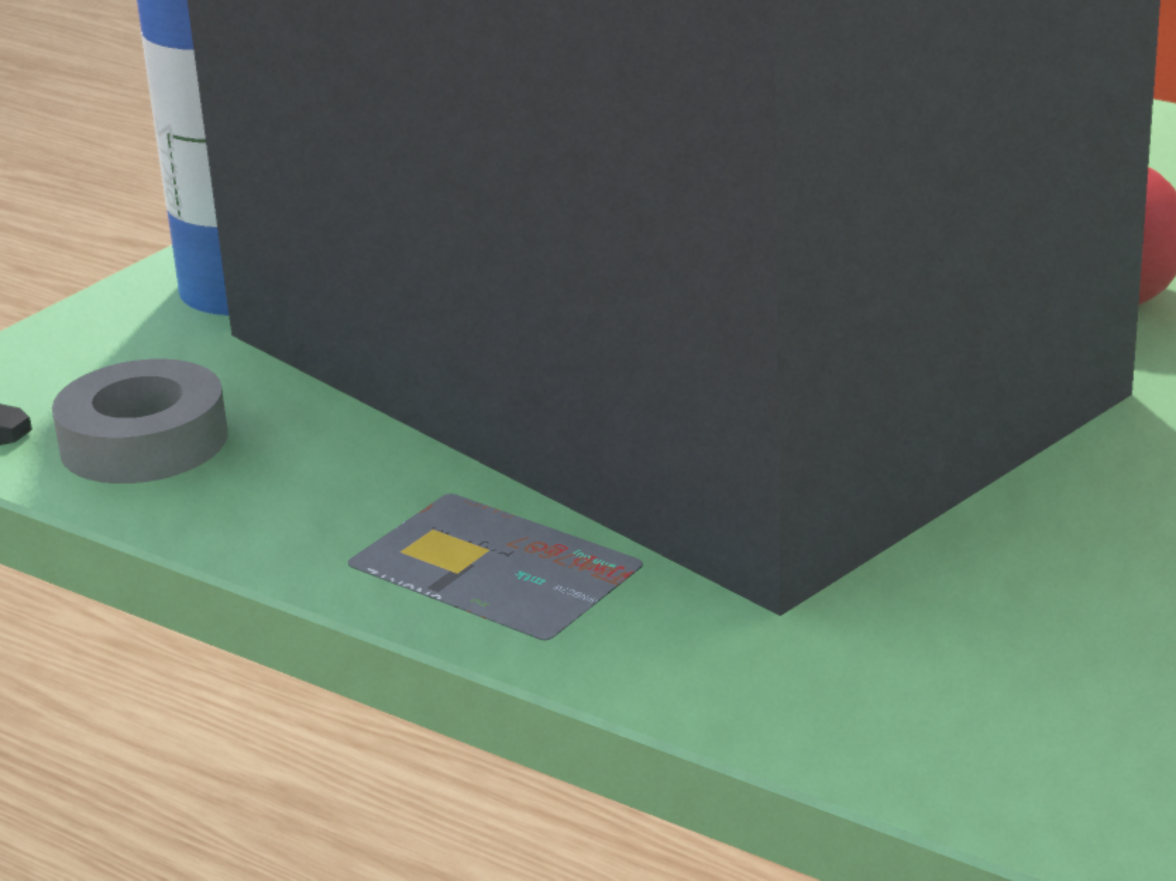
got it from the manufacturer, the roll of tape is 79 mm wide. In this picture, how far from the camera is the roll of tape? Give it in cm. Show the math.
True size = 7.9 cm (as stated)
Opposite edges: (56, 435), (223, 407)
Apparent size = sqrt((223 - 56)^2 + (435 - 407)^2) = 169 px
Focal length ≈ 2230 px
Distance = focal length * true size / apparent size = 2230 * 7.9 / 169 = 104.2 cm
